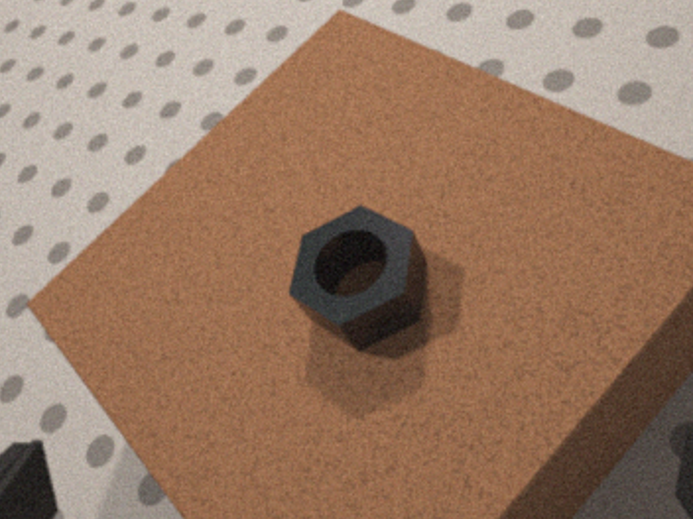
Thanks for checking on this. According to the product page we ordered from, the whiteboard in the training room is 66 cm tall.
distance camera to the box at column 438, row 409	16.4 cm
